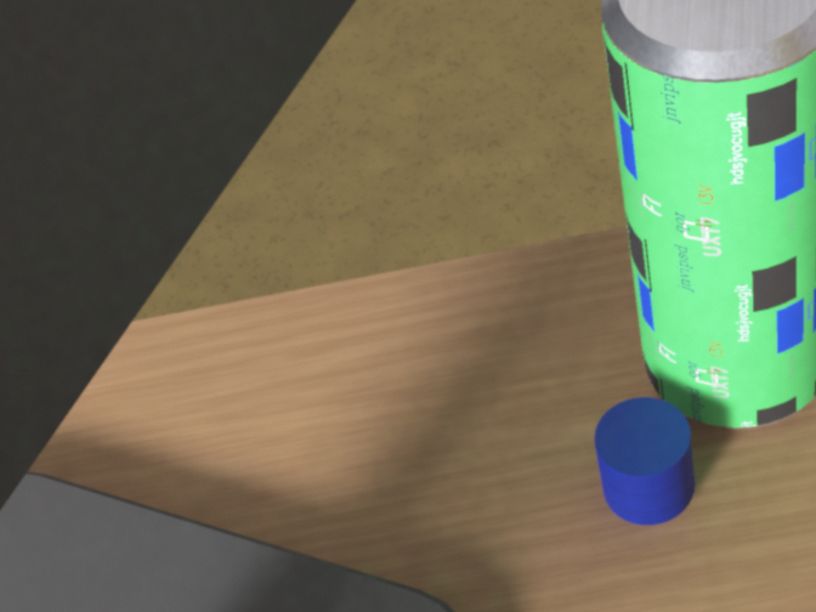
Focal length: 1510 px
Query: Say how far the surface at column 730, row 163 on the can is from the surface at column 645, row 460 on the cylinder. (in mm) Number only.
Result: 88
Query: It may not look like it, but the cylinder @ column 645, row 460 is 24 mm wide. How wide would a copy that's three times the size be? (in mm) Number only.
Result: 72
